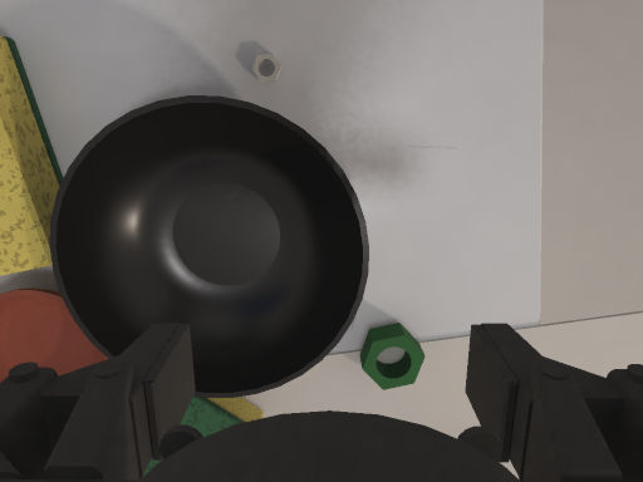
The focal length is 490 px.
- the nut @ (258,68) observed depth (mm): 248
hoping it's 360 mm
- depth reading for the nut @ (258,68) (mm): 248
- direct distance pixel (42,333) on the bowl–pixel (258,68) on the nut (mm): 196
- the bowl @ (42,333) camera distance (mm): 285
